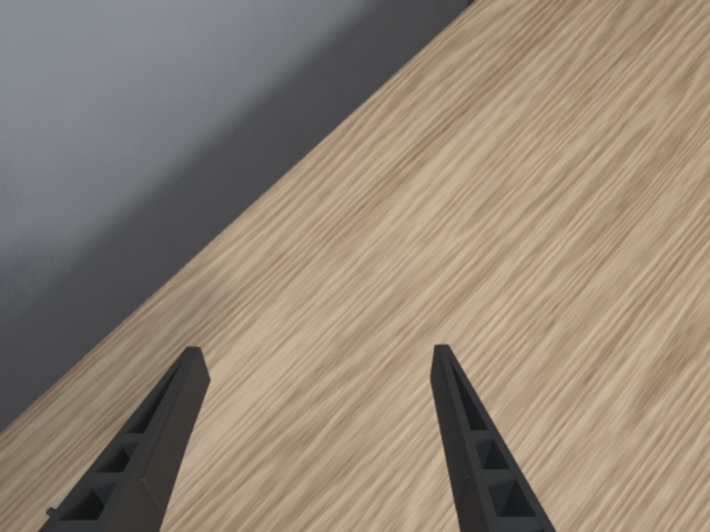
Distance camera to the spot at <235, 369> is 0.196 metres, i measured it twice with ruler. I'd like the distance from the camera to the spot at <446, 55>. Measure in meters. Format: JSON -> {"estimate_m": 0.244}
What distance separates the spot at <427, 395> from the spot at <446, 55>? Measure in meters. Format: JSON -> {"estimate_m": 0.195}
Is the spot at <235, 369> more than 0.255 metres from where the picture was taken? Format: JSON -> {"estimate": false}
